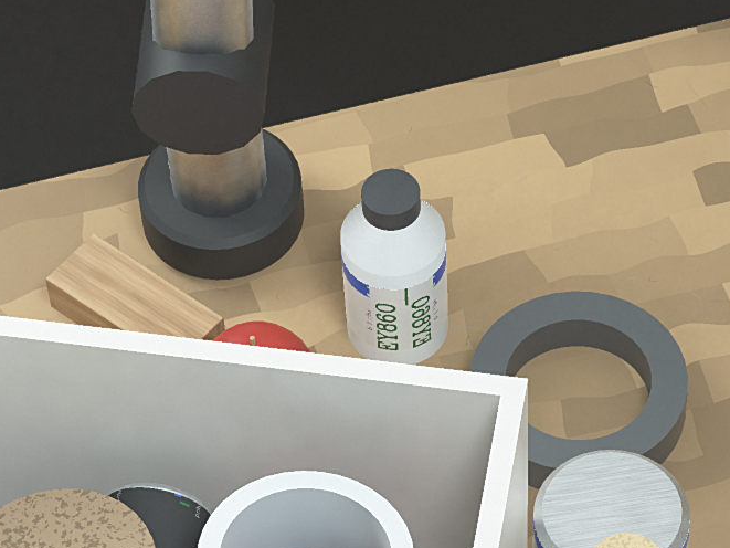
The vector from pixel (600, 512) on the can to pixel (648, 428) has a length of 0.14 metres.
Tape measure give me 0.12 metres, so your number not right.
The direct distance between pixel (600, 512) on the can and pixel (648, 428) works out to 0.12 metres.
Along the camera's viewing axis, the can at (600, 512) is 1.31 metres out.
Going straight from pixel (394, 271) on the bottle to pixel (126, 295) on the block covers 0.14 metres.
